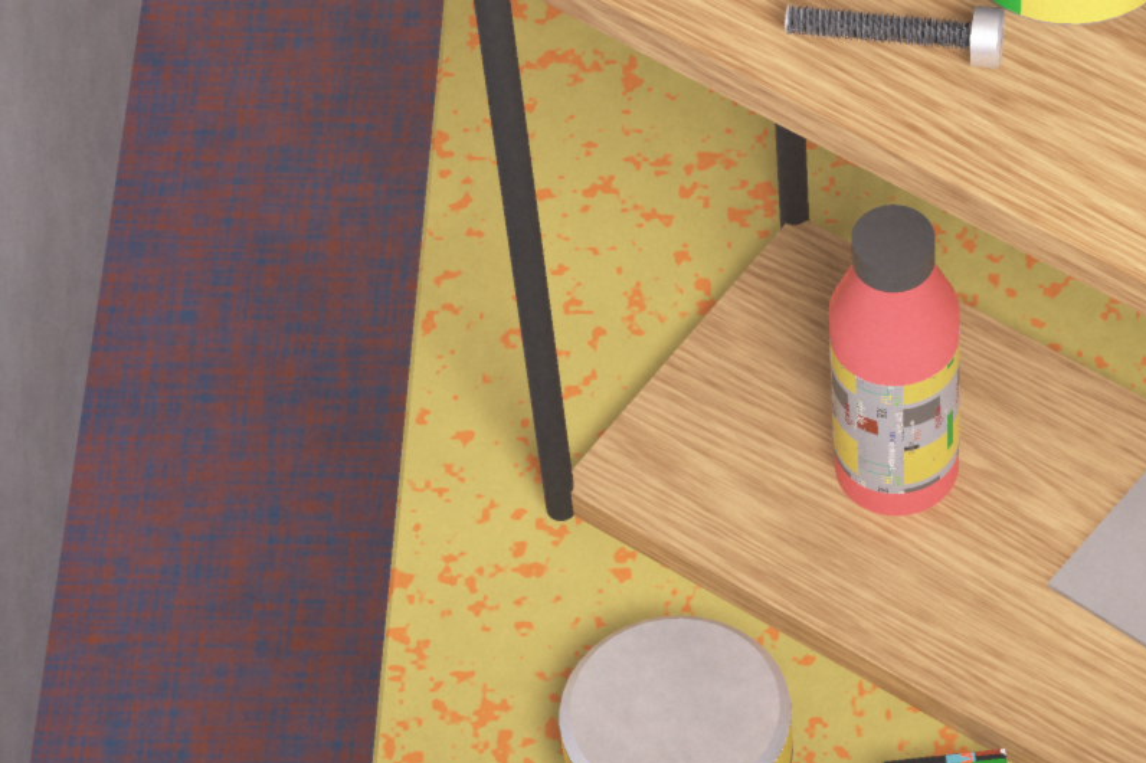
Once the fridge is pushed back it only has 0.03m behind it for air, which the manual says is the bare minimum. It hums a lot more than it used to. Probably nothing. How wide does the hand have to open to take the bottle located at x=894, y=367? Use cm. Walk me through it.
Depth ~ 151.0 cm
Edges: (831, 359), (959, 359)
Size in the image = 959 - 831 = 128 px
Focal length ~ 4110 px
True size = depth * size in the image / focal length = 151.0 * 128 / 4110 = 4.7 cm
